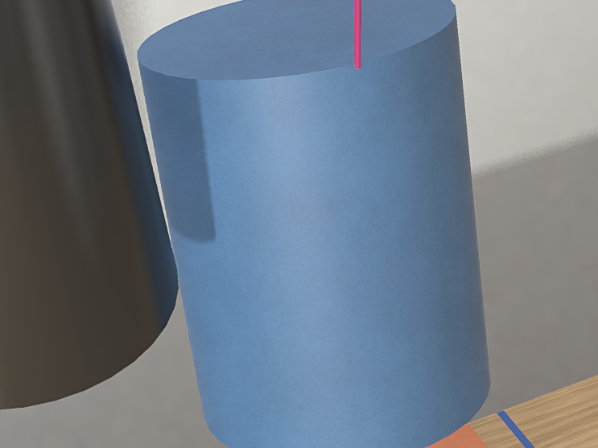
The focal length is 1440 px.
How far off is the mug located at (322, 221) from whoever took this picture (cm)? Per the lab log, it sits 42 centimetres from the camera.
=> 42
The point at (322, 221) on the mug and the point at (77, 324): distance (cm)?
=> 9.1
